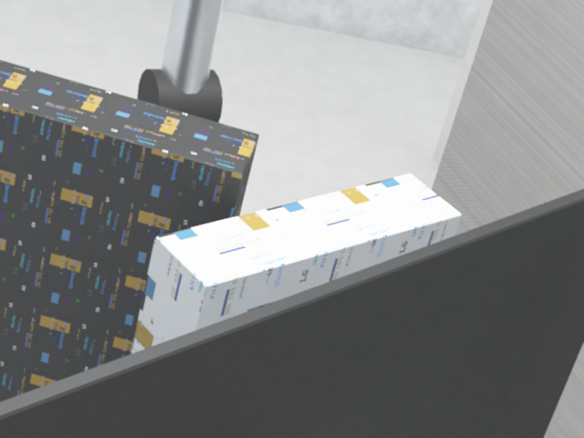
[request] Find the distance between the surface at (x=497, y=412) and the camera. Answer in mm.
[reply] 827 mm.
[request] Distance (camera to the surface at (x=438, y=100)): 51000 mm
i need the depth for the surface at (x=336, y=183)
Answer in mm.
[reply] 3058 mm.
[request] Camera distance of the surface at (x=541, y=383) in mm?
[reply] 847 mm.
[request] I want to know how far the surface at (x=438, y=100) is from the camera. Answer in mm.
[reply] It looks closer to 3484 mm, so I'd double-check that 51000 mm.
